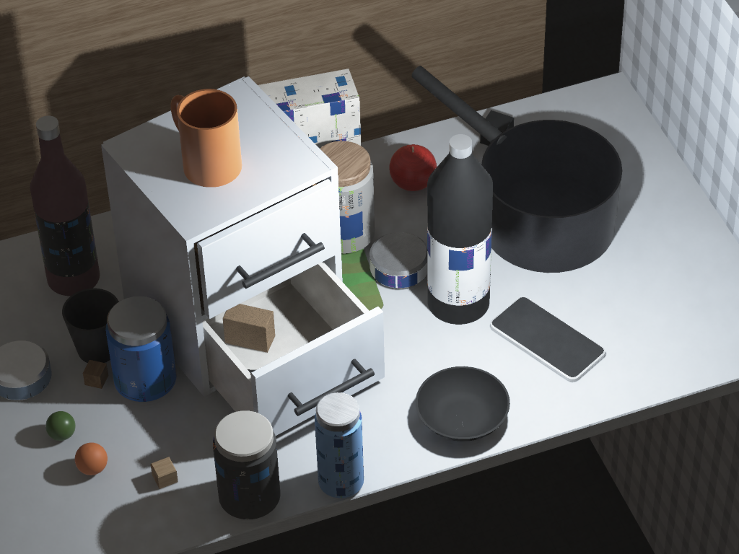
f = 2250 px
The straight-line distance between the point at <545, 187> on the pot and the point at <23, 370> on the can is 0.8 m.
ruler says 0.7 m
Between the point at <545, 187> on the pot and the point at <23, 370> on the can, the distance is 0.7 m.
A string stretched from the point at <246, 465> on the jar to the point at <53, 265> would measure 0.4 m.
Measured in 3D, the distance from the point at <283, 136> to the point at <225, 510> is 0.4 m.
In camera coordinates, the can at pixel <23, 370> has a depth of 2.6 m.
